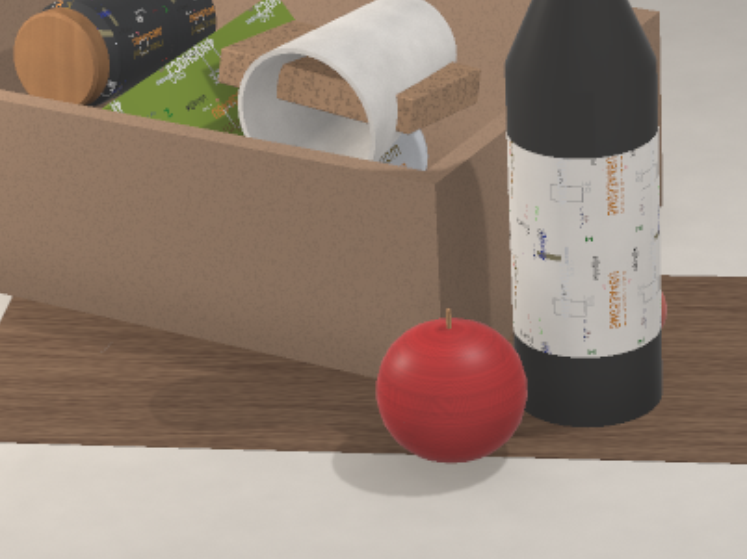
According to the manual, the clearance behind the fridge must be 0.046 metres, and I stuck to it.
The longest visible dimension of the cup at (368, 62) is 0.12 metres.
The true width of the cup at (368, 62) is 0.08 metres.
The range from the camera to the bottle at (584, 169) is 1.84 metres.
